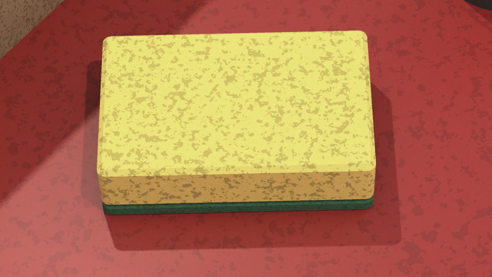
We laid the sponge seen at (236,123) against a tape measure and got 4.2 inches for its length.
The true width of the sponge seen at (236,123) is 2.9 inches.
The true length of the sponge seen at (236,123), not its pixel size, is 4.2 inches.
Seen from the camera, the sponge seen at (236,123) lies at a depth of 26.3 inches.
